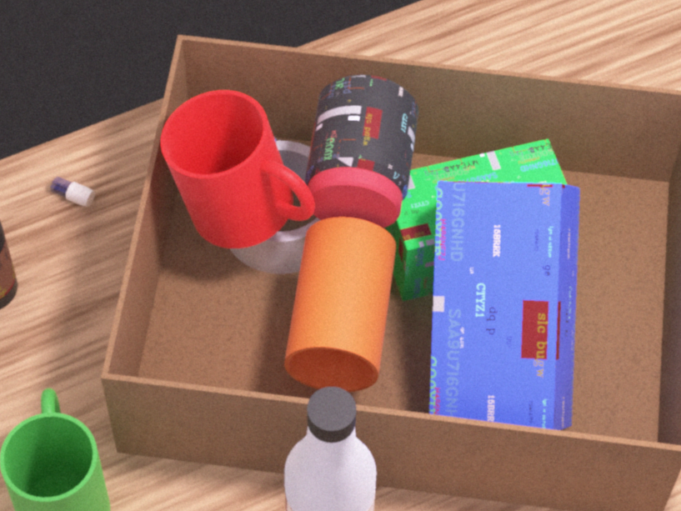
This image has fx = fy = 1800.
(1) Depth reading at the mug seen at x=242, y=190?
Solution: ~1288 mm.
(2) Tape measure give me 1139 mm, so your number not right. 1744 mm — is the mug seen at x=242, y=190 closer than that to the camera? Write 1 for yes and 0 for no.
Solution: 1
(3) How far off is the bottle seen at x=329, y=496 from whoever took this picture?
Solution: ~1015 mm.
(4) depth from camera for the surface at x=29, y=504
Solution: ~1075 mm.
